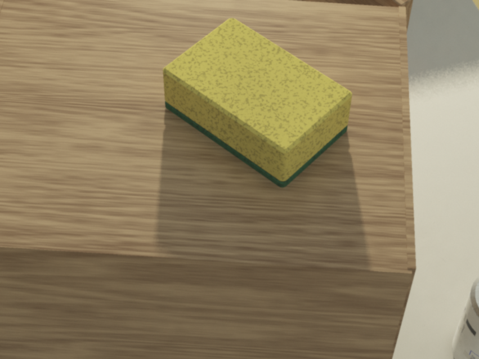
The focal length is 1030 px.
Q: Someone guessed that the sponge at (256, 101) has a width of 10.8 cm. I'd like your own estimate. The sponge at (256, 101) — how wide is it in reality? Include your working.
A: Distance from the camera ≈ 71.4 cm
Endpoints: (222, 146), (287, 52)
Apparent size = √((287 - 222)² + (146 - 52)²) = 114 px
Actual size = distance from the camera × apparent size / focal length = 71.4 × 114 / 1030 = 7.9 cm
